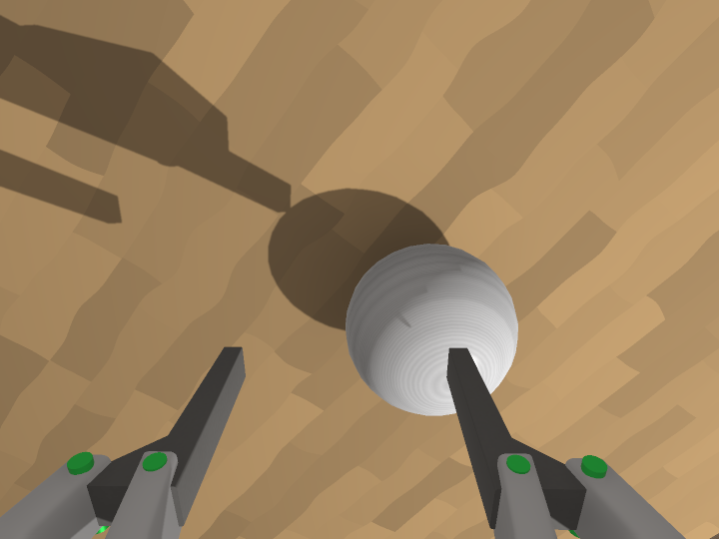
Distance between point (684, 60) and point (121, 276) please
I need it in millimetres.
251

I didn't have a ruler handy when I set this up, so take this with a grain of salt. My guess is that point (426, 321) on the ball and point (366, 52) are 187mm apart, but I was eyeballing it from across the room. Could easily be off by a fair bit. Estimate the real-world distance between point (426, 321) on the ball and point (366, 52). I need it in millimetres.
101

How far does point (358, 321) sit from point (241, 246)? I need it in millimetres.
67

